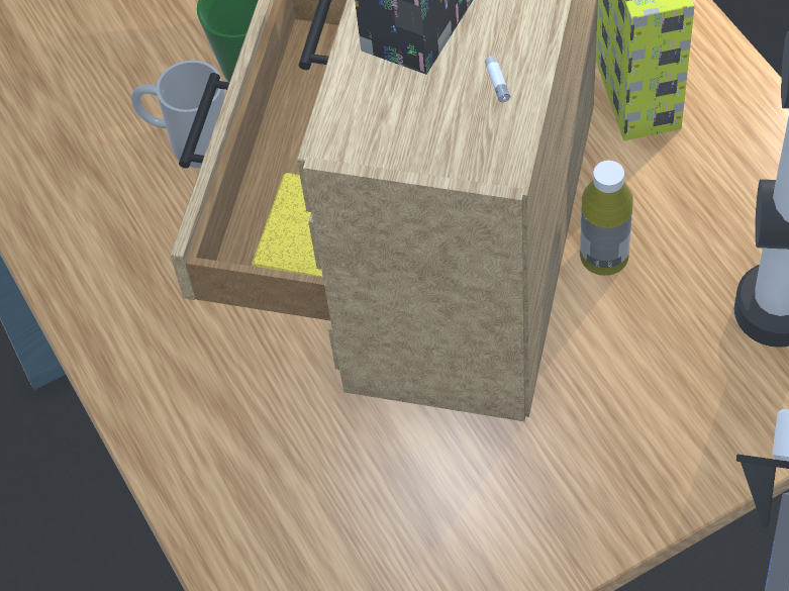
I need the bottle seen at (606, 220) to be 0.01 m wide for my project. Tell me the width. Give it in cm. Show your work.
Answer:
Depth ≈ 184.5 cm
Edges: (581, 216), (630, 219)
Size in pixels = √((630 − 581)² + (219 − 216)²) = 49 px
Focal length ≈ 1850 px
Actual size = depth × size in pixels / focal length = 184.5 × 49 / 1850 = 4.9 cm
